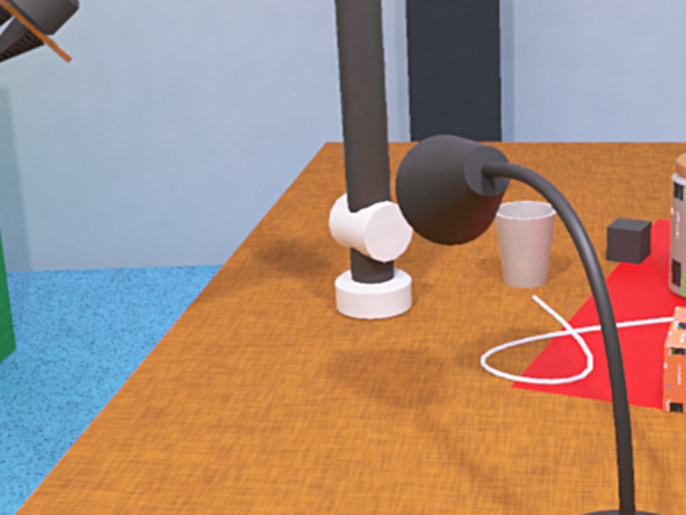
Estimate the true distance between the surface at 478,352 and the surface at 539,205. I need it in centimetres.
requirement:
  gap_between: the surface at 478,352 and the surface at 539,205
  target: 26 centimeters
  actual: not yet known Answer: 25.2
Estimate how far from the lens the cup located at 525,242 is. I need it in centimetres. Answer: 144.1
